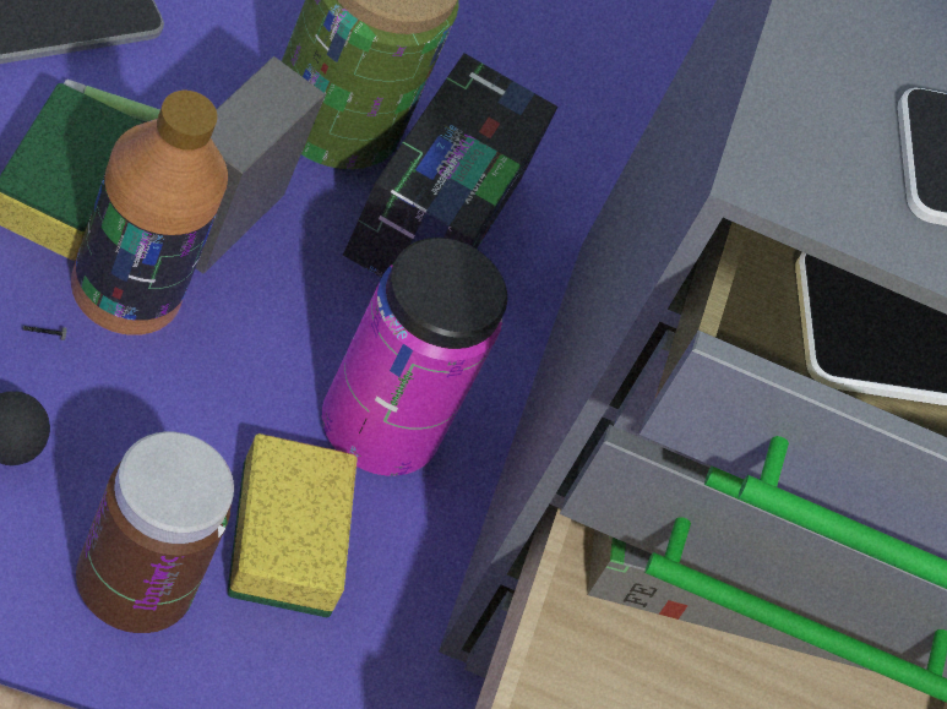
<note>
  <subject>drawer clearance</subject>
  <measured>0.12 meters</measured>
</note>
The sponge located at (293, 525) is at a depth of 1.63 meters.
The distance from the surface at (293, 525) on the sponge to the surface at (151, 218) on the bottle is 0.18 meters.
